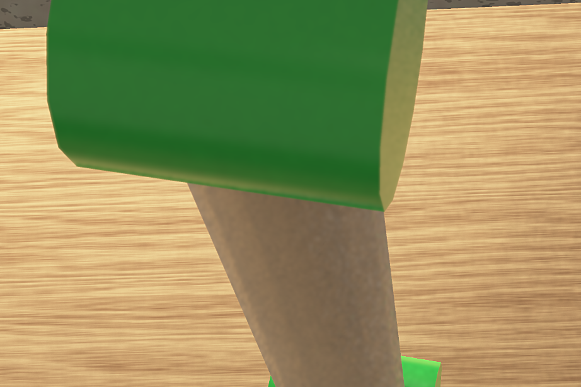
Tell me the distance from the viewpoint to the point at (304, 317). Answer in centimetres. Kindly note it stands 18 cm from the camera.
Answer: 18
